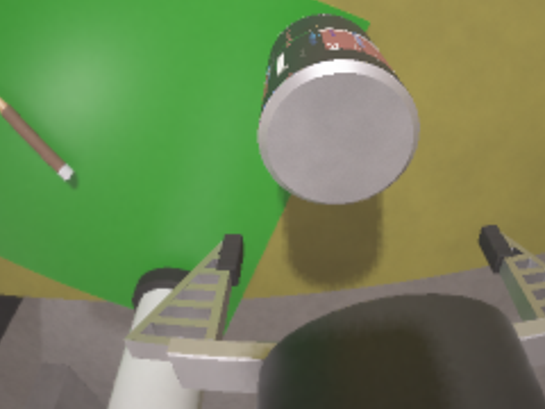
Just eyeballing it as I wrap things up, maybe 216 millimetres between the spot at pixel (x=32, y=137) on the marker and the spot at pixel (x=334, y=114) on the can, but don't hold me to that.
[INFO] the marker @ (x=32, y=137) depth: 301 millimetres
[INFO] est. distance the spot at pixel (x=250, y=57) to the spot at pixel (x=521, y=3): 198 millimetres
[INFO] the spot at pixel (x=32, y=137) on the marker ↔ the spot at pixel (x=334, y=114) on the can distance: 256 millimetres
